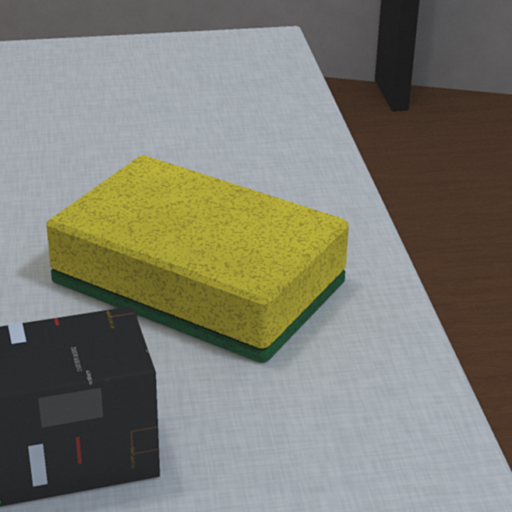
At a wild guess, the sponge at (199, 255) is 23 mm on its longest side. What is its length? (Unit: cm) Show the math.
Depth ≈ 48.3 cm
Opposite edges: (62, 210), (326, 299)
Span in pixels = √((326 − 62)² + (299 − 210)²) = 279 px
Focal length ≈ 1200 px
Real span = depth × span in pixels / focal length = 48.3 × 279 / 1200 = 11.2 cm
